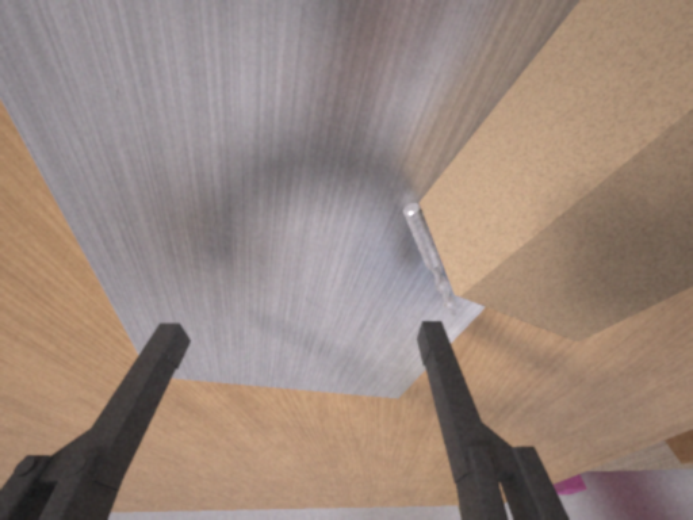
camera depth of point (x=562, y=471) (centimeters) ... 48
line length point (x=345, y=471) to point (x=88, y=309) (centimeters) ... 48
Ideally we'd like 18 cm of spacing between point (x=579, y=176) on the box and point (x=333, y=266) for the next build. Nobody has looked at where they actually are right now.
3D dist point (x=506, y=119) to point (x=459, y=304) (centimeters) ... 10
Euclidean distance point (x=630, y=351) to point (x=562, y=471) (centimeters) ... 46
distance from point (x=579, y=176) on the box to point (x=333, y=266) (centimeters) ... 10
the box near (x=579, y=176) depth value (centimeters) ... 5
